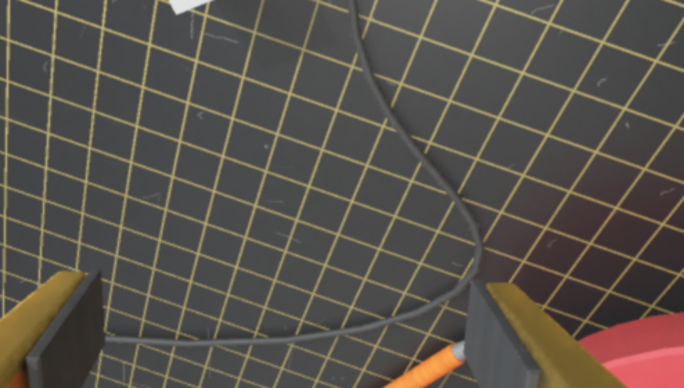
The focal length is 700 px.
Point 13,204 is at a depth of 30 cm.
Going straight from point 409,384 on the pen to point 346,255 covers 7 cm.
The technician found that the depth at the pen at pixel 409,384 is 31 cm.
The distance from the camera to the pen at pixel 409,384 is 31 cm.
